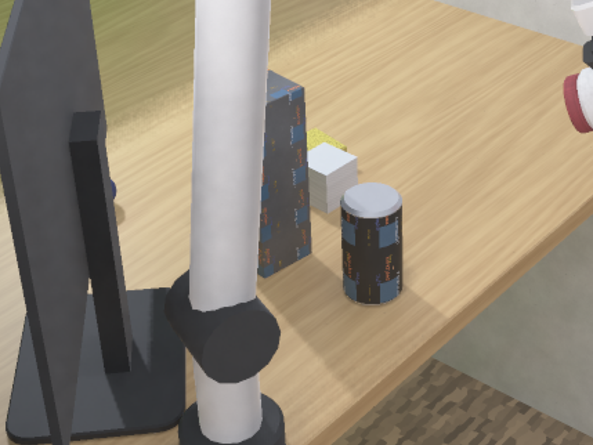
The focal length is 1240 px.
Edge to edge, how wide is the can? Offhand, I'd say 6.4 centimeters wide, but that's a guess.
The can: about 6.3 centimeters.
